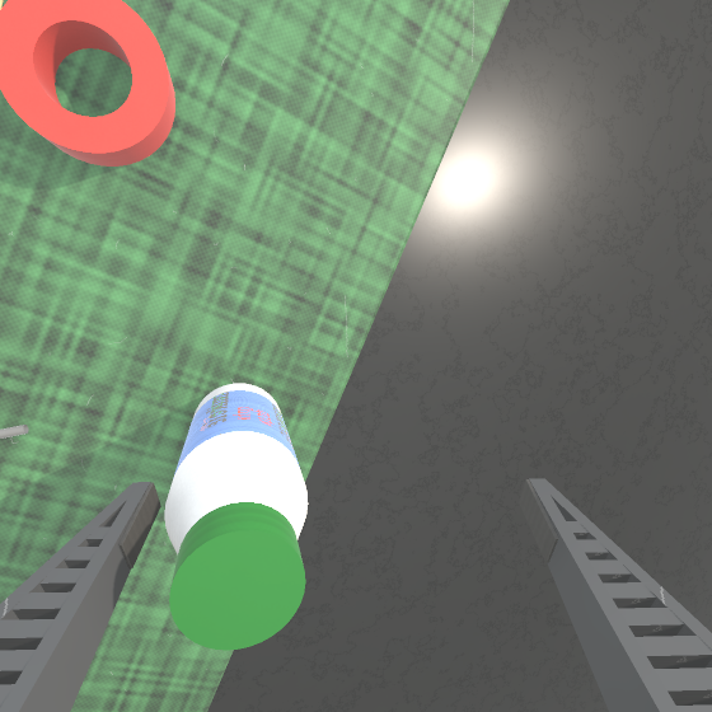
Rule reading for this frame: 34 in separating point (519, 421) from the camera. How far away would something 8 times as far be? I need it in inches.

272 in

